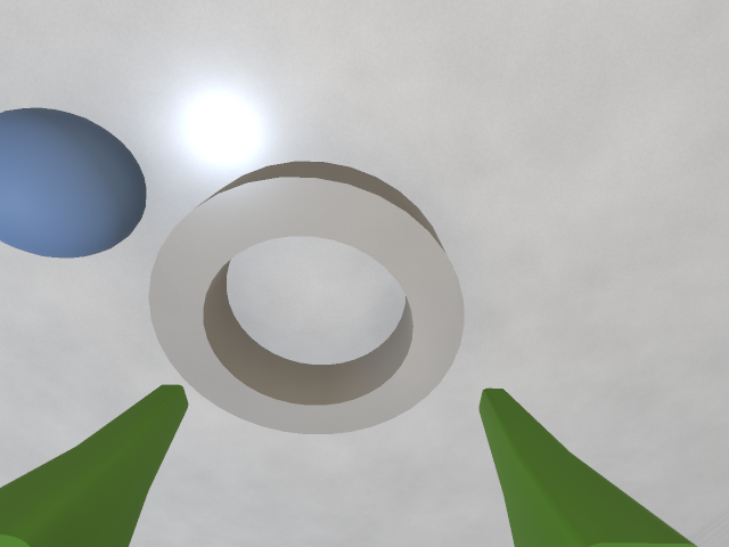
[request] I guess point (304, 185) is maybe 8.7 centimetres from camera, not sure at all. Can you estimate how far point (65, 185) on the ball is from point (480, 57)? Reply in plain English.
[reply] 12.2 centimetres or so.
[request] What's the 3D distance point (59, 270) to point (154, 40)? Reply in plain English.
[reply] About 9.9 centimetres.
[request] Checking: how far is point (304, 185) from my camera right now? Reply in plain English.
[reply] I'd say 10.2 centimetres.
